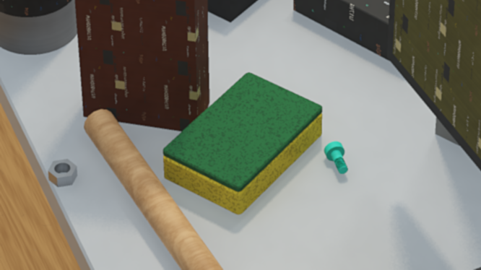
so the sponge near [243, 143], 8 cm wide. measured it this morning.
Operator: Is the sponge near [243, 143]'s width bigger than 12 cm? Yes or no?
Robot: No.
